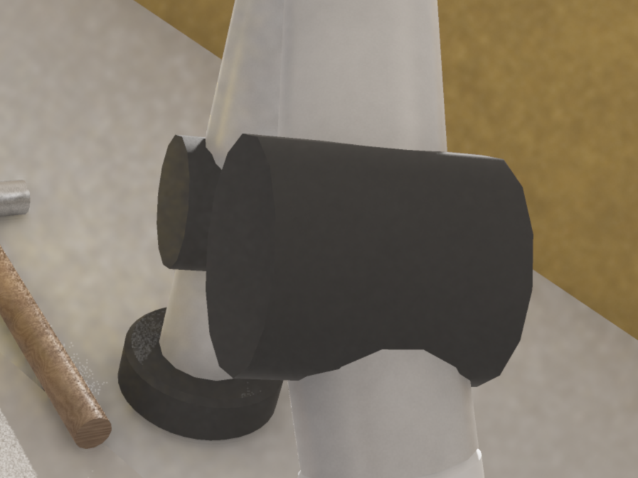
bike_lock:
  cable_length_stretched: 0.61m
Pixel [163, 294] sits 1.06m from the camera.
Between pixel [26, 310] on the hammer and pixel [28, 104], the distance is 0.34m.
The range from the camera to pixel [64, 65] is 1.34m.
